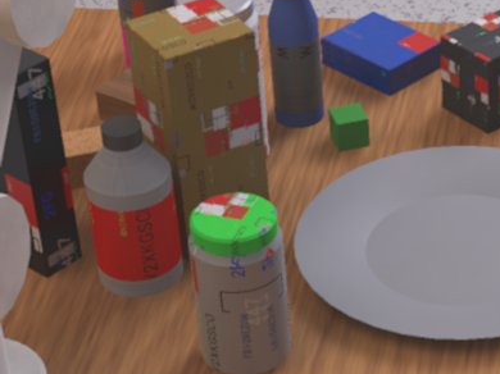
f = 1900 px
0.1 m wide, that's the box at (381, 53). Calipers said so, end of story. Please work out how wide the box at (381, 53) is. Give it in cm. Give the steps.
Actual size ≈ 10.0 cm (from the question)
So the width is 10.0 cm.
